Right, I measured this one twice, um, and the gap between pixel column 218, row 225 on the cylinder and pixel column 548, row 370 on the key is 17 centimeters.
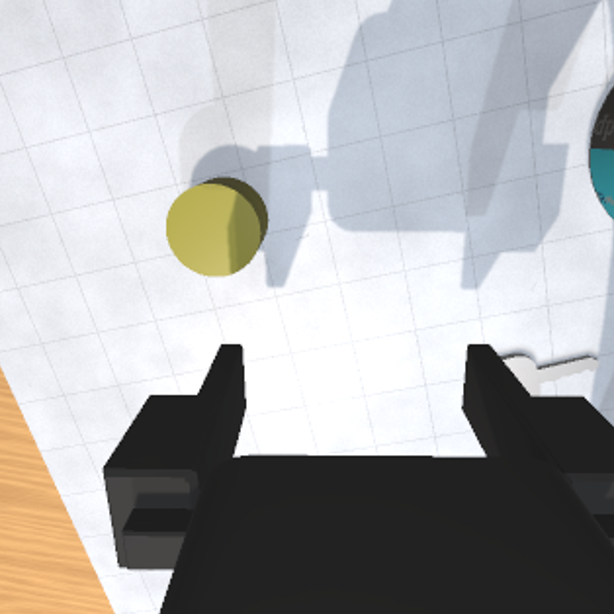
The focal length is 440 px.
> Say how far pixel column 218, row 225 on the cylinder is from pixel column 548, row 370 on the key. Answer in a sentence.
It's 17 centimeters, as stated.
